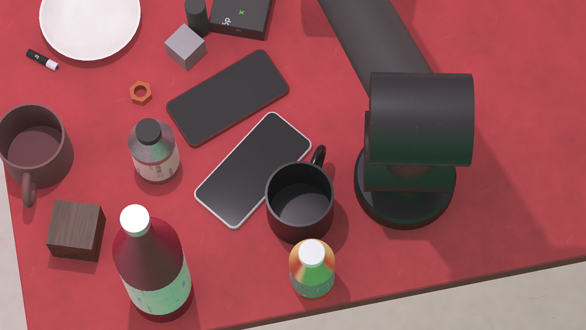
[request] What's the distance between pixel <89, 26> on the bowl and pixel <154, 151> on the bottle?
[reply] 0.25 m.
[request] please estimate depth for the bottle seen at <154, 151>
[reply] 1.87 m.
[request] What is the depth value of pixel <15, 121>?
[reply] 1.94 m.
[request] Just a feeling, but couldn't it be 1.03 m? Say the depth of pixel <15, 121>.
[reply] 1.94 m.
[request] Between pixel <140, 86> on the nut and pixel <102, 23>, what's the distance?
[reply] 0.1 m.
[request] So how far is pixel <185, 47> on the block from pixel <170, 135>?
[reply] 0.15 m.
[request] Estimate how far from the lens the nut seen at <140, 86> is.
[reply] 1.99 m.
